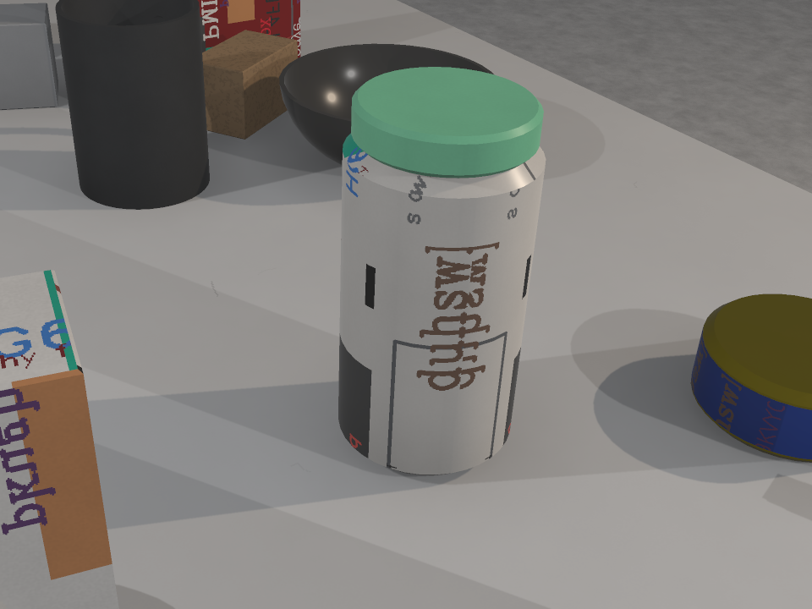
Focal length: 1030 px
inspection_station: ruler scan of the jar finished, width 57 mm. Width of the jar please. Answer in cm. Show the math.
True size = 5.7 cm (given)
So the width is 5.7 cm.
